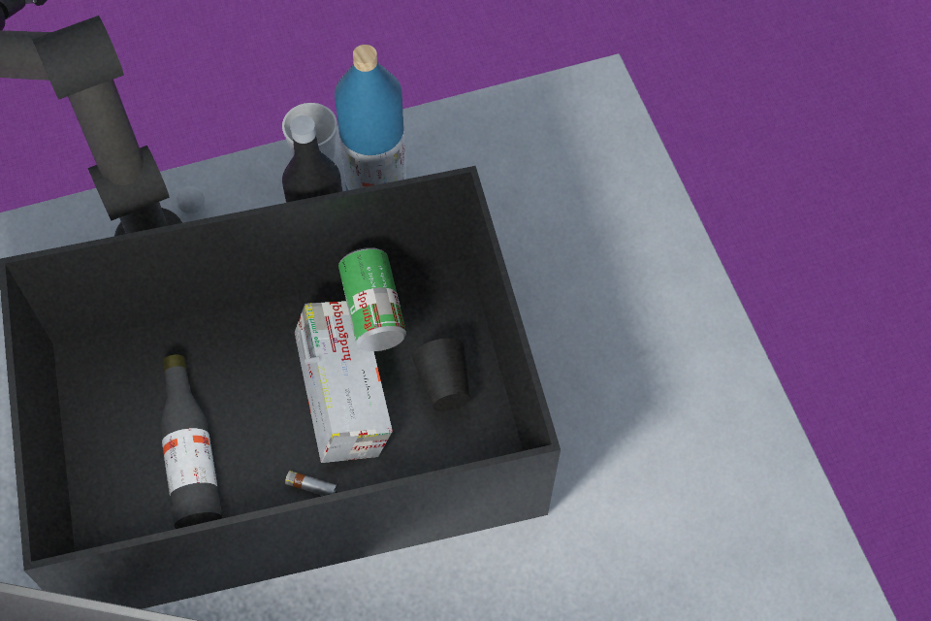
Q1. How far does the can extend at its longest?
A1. 0.13 metres

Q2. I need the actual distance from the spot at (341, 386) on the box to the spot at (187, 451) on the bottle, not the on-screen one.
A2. 0.21 metres

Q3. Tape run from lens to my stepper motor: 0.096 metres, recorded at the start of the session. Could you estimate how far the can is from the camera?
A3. 1.64 metres

